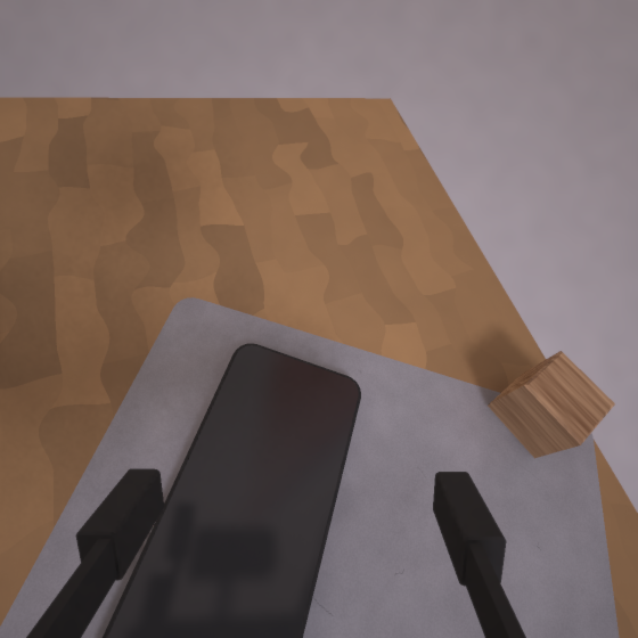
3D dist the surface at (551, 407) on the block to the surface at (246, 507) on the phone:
0.15 m
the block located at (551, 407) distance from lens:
0.188 m
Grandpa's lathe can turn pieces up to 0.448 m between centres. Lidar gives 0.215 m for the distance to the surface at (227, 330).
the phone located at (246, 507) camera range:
0.167 m
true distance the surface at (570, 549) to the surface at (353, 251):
0.2 m
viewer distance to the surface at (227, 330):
0.215 m
